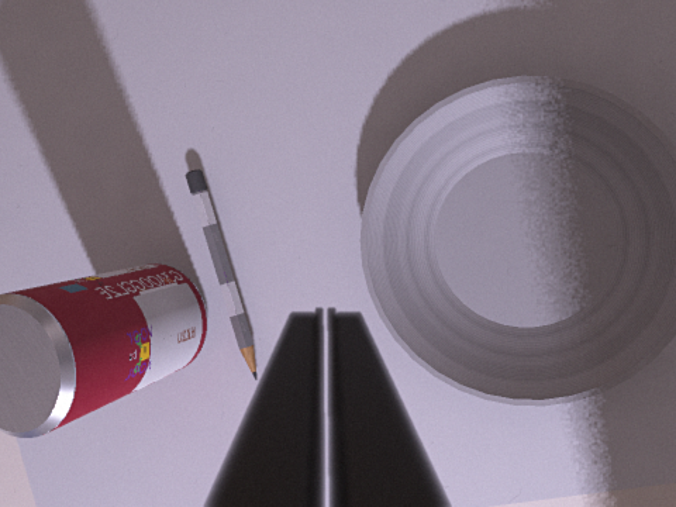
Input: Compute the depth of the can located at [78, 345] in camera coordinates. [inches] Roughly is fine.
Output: 12 in
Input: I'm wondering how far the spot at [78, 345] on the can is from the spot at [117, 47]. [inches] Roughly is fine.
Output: 8 in
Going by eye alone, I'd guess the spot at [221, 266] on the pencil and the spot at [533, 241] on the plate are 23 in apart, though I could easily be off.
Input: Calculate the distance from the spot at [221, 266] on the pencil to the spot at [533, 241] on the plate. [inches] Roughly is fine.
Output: 7 in
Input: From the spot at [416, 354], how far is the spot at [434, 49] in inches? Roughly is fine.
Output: 6 in
